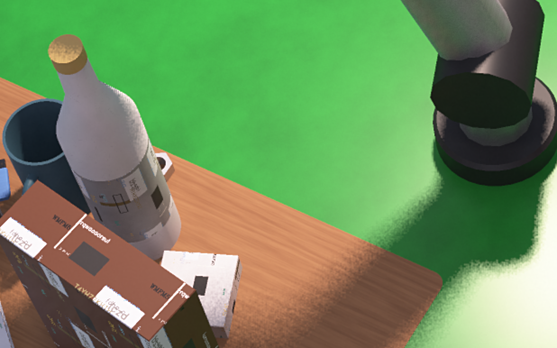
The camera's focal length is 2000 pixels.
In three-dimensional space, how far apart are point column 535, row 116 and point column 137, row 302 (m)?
0.5 meters
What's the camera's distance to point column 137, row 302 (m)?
1.56 meters
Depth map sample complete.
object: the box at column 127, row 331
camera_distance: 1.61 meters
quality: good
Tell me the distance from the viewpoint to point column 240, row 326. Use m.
1.91 meters
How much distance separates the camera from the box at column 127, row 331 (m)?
1.61 meters
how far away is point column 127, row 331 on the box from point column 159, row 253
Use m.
0.36 meters
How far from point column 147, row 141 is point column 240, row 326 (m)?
0.2 meters
